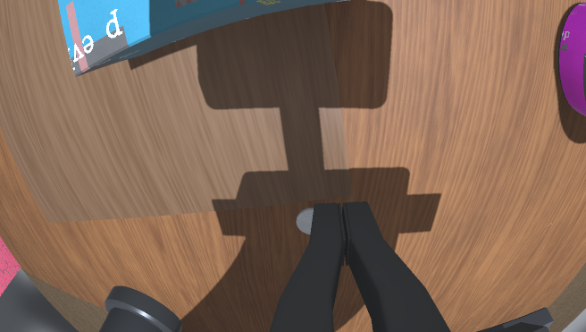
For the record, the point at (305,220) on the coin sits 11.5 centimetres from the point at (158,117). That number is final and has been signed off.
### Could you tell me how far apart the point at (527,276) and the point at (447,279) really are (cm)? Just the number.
12.4

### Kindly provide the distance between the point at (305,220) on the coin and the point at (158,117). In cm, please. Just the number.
11.5

